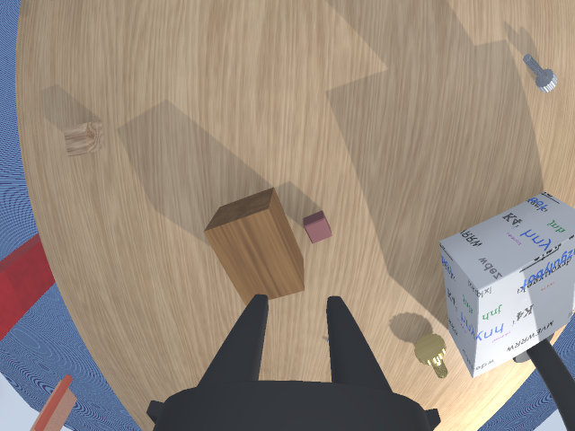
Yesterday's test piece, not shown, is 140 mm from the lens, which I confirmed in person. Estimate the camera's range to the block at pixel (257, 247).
It's roughly 200 mm from the lens.
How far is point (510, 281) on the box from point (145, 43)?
350 mm or so.
